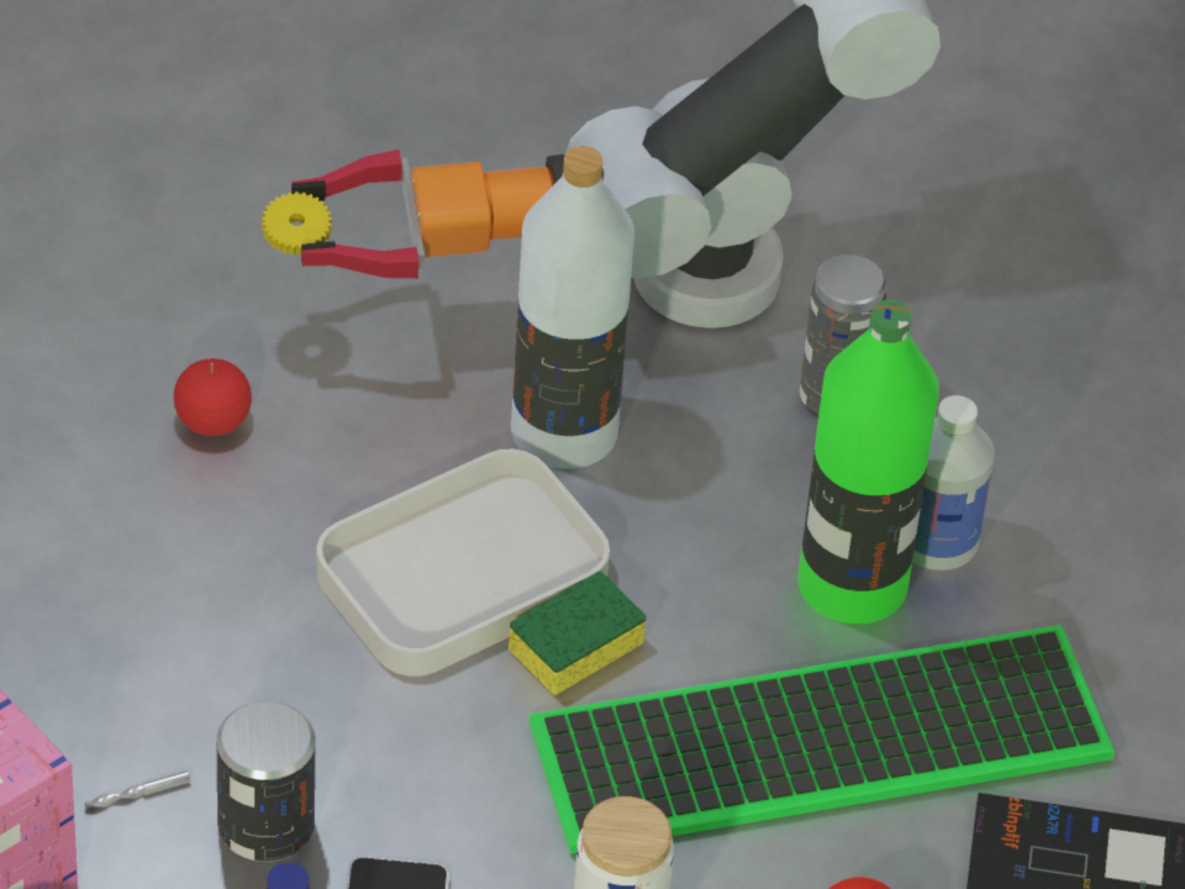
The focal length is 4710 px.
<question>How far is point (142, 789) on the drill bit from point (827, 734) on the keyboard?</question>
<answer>0.53 metres.</answer>
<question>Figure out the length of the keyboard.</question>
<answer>0.43 metres.</answer>
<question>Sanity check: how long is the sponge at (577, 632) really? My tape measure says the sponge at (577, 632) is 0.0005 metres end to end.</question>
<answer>Roughly 0.1 metres. The 0.0005 metres figure must have the wrong number or unit.</answer>
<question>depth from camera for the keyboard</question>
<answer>3.63 metres.</answer>
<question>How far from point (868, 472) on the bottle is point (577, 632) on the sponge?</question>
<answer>0.26 metres.</answer>
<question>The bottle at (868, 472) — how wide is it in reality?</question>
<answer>0.09 metres.</answer>
